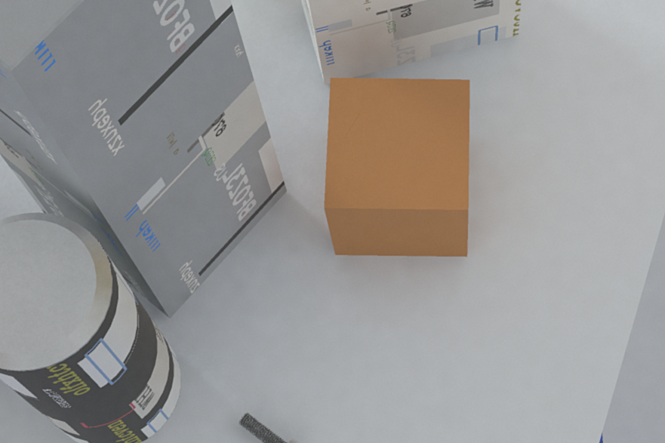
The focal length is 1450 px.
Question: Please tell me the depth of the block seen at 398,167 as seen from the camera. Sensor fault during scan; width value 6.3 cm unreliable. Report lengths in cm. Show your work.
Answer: True span: about 5.5 cm
Opposite edges: (326, 166), (468, 168)
Span in the image = sqrt((468 - 326)^2 + (168 - 166)^2) = 142 px
Depth = focal length * true span / span in the image = 1450 * 5.5 / 142 = 56.2 cm
